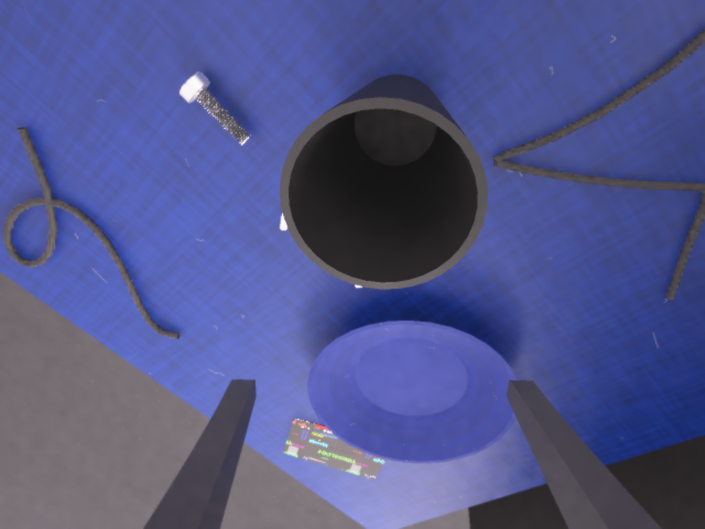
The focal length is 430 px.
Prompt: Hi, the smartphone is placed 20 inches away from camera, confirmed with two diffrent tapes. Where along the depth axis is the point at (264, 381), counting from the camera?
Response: 13.4 inches

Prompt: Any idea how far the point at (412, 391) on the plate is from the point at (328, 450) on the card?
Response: 4.4 inches

